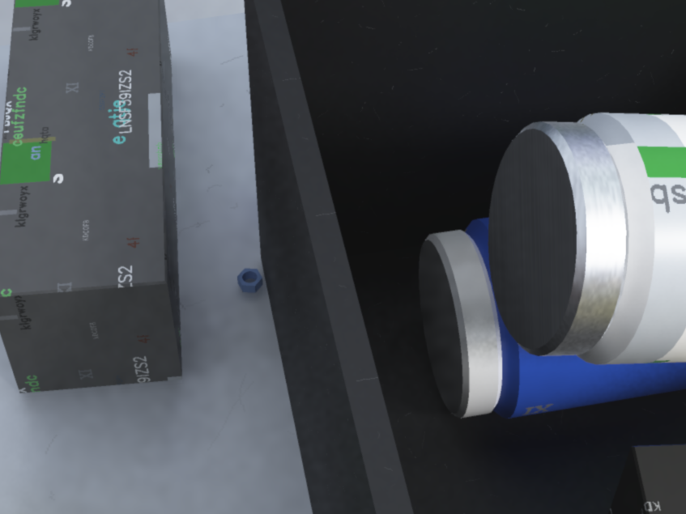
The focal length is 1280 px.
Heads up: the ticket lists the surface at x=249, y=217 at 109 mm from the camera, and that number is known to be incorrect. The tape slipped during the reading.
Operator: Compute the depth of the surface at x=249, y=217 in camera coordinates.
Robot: About 588 mm
